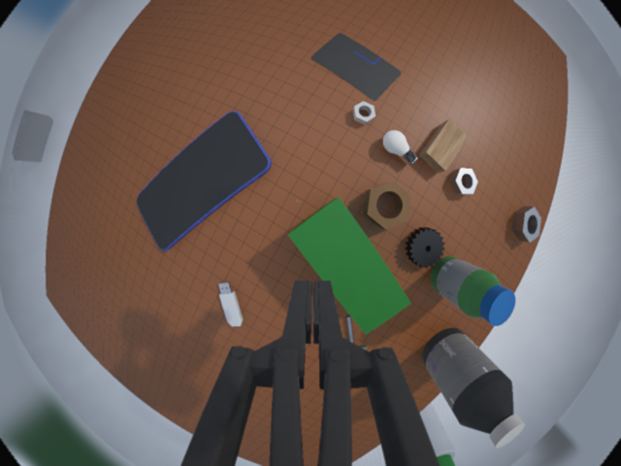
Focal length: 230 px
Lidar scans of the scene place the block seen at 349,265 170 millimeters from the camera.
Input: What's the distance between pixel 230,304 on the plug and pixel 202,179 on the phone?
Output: ~136 millimeters.
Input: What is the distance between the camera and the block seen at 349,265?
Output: 170 millimeters.
